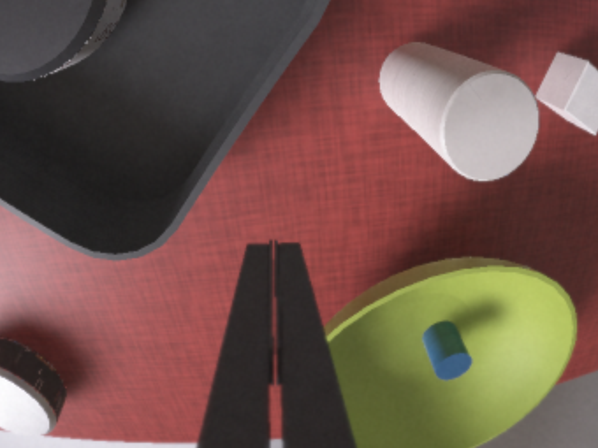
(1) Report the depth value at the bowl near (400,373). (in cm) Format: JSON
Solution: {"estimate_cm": 28.2}
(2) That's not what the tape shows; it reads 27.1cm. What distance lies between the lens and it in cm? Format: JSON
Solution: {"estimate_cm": 27.1}
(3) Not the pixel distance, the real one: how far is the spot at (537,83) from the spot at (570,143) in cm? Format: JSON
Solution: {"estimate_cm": 4.3}
